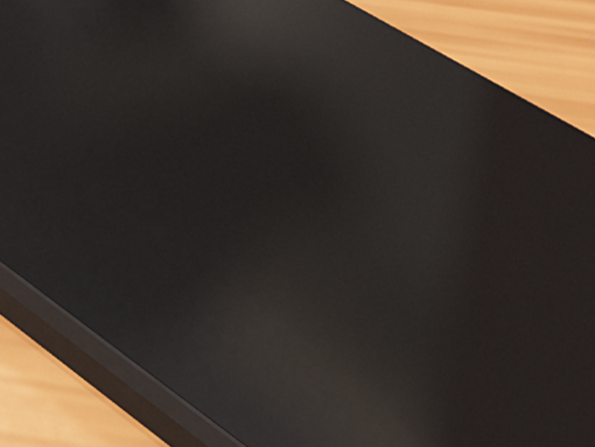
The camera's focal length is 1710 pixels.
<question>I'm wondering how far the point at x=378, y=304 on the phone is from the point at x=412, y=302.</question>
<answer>0.004 m.</answer>
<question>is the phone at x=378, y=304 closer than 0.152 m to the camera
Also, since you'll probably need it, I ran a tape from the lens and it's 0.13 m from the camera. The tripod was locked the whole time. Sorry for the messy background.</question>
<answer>Yes.</answer>
